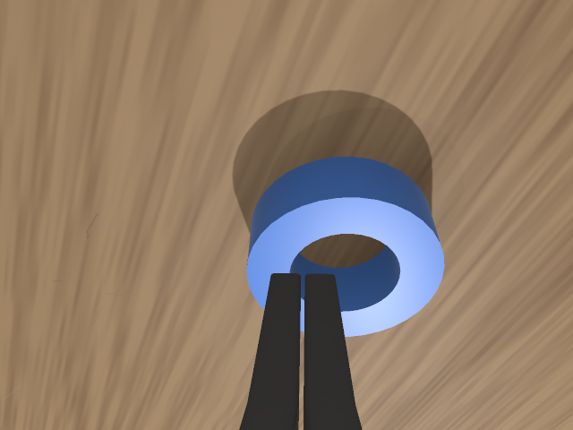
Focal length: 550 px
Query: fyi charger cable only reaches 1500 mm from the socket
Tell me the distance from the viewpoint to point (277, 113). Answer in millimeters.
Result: 146 mm
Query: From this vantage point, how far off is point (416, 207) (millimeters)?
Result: 148 mm
